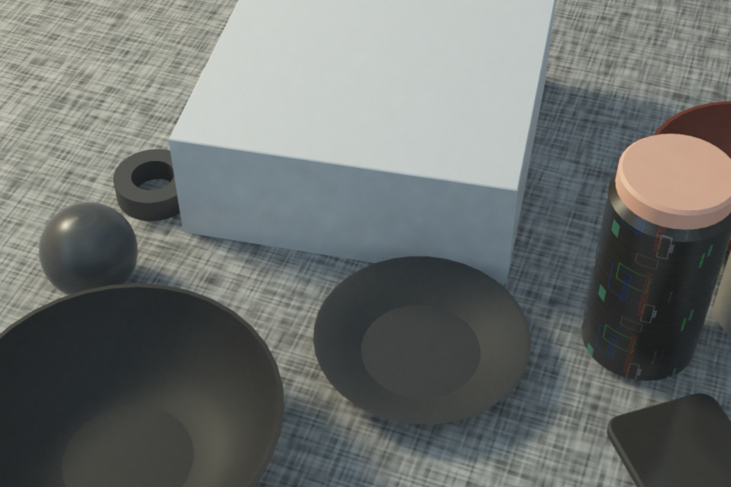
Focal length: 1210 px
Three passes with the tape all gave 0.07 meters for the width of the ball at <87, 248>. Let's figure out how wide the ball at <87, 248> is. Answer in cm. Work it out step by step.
Actual span: about 7.0 cm (from the question)
So the width is 7.0 cm.
